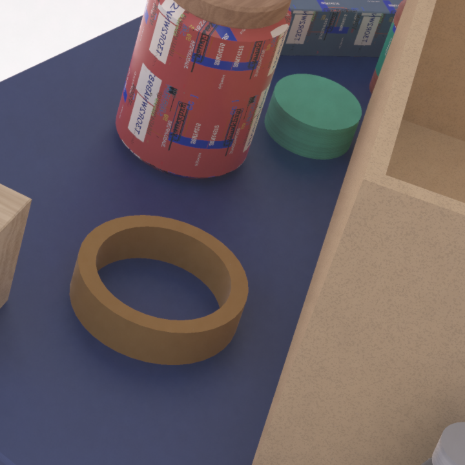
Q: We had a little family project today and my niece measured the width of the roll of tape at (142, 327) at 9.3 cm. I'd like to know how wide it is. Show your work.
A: Actual span ≈ 9.3 cm (given)
So the width is 9.3 cm.
